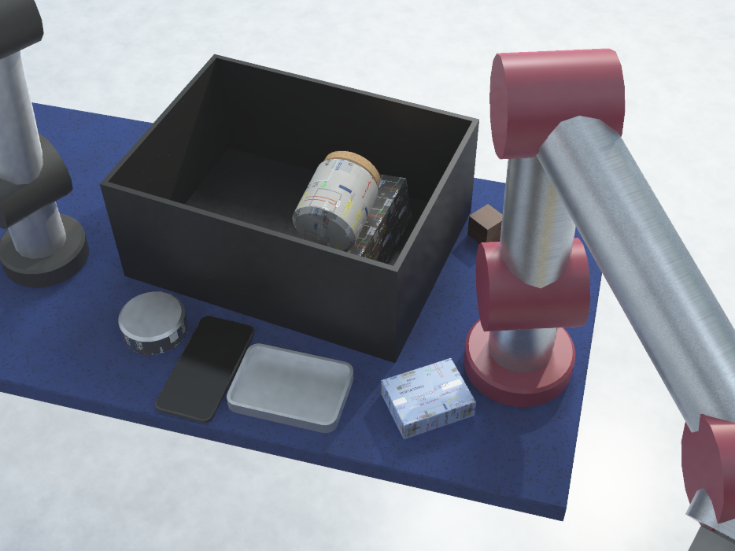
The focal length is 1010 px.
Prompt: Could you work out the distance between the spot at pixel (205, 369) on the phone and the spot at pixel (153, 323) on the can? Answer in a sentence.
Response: The Euclidean distance from the spot at pixel (205, 369) on the phone to the spot at pixel (153, 323) on the can measures 9.2 centimetres.

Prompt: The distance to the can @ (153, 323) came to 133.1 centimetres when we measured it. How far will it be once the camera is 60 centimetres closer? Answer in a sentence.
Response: That would be 73.1 centimetres.

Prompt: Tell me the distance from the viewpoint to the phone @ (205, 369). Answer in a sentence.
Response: Along the camera's viewing axis, the phone @ (205, 369) is 131.3 centimetres out.

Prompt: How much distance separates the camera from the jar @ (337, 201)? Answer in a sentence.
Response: In camera coordinates, the jar @ (337, 201) has a depth of 129.4 centimetres.

